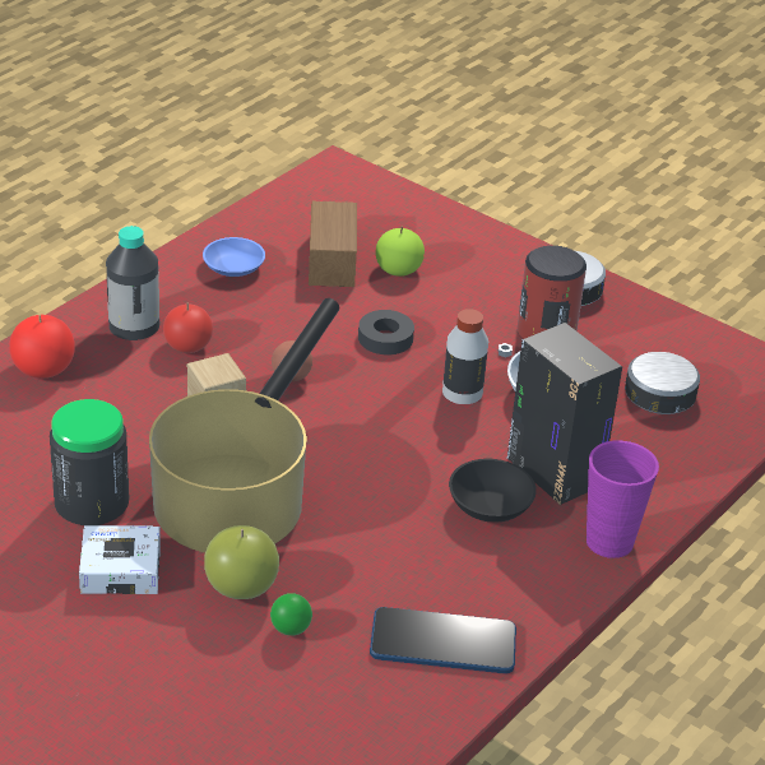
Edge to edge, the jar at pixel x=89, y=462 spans 0.3 feet.
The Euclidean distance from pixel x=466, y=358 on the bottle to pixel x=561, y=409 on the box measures 0.6 feet.
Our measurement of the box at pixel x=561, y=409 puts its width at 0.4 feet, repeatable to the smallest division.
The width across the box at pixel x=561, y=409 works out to 0.4 feet.
